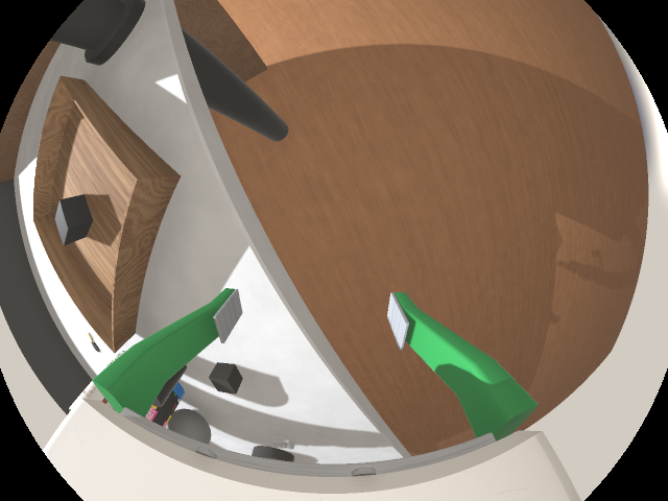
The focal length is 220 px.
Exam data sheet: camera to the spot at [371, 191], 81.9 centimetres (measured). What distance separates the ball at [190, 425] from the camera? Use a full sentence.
The ball at [190, 425] sits 17.2 centimetres from the camera.
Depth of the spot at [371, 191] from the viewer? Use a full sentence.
Seen from the camera, the spot at [371, 191] lies at a depth of 81.9 centimetres.
